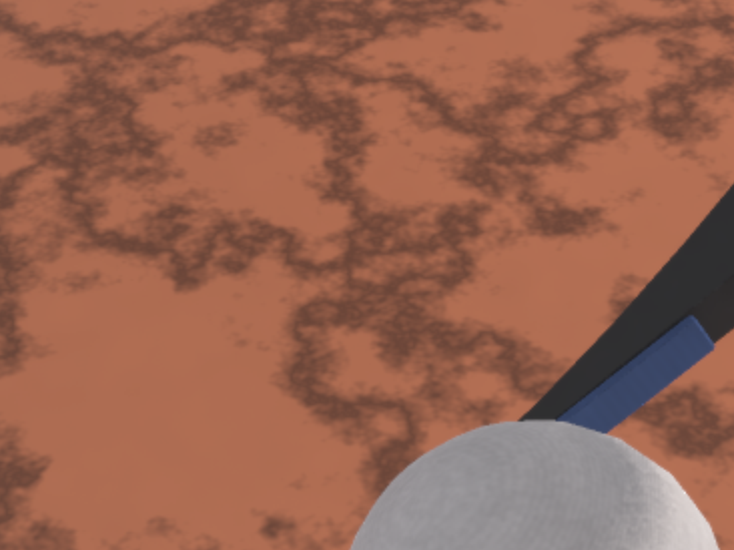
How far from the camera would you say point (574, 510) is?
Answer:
17cm
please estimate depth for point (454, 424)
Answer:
64cm
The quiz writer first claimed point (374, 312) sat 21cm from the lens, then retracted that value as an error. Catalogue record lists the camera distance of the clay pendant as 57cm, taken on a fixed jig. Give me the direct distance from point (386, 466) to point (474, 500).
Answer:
46cm
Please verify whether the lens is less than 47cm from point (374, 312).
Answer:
No
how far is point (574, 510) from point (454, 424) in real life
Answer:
47cm
